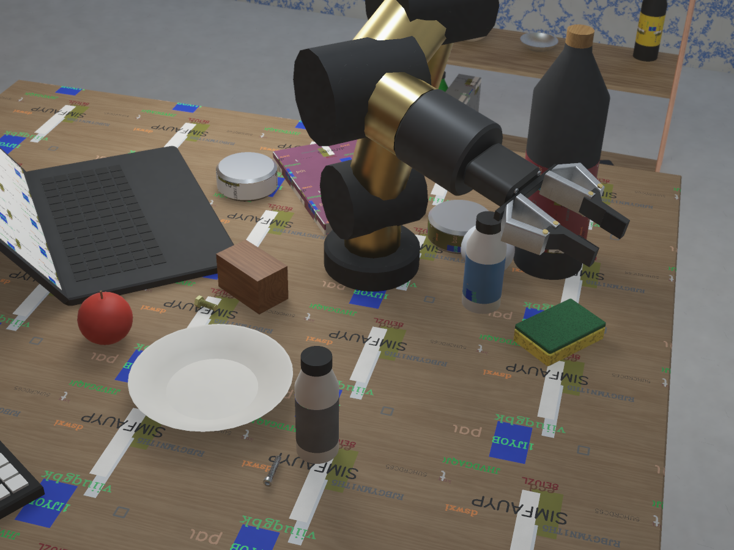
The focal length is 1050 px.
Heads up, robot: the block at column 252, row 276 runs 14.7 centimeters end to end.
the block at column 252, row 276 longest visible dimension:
14.7 centimeters.
